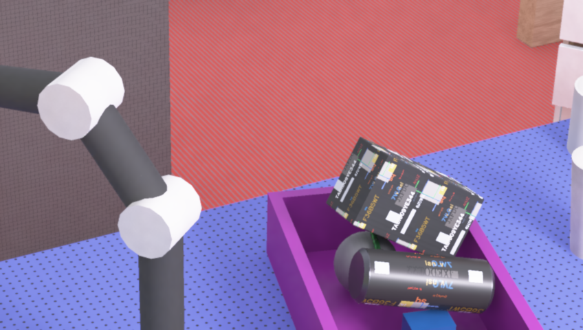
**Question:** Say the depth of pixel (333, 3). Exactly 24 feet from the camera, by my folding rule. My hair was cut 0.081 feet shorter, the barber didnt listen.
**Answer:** 24 feet.

